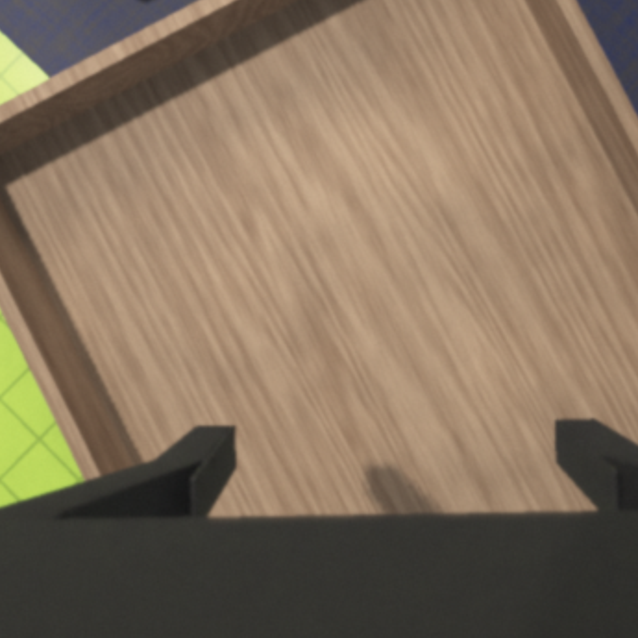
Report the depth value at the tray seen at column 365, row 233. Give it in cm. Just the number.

22.9

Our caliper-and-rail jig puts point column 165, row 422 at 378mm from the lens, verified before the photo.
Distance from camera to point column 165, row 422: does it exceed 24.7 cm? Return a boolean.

true

